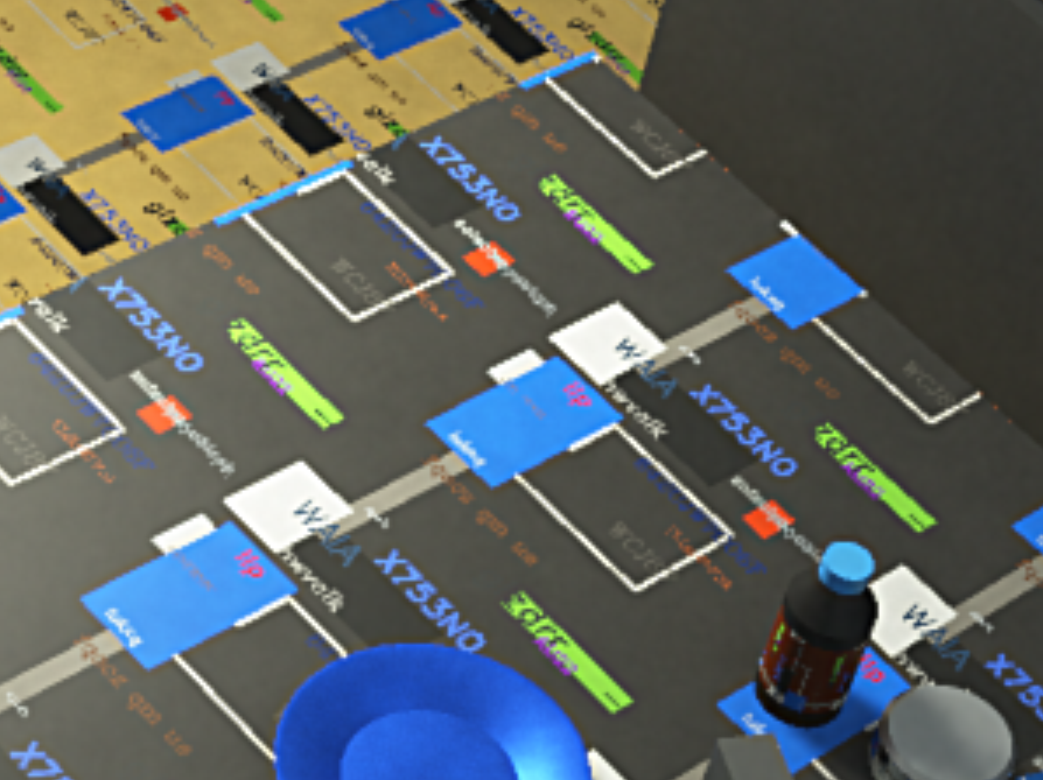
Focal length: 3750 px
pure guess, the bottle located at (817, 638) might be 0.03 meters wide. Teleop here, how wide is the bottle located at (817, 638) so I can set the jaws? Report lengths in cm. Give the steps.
Distance from the camera ≈ 222.3 cm
Edges: (780, 618), (861, 650)
Apparent size = √((861 - 780)² + (650 - 618)²) = 87 px
Real size = distance from the camera × apparent size / focal length = 222.3 × 87 / 3750 = 5.2 cm
